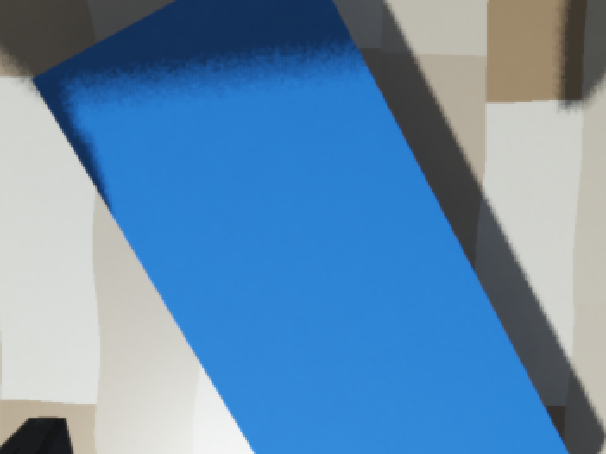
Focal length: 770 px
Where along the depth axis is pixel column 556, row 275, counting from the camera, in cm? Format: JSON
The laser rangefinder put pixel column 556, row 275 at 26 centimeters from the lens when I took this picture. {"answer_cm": 26}
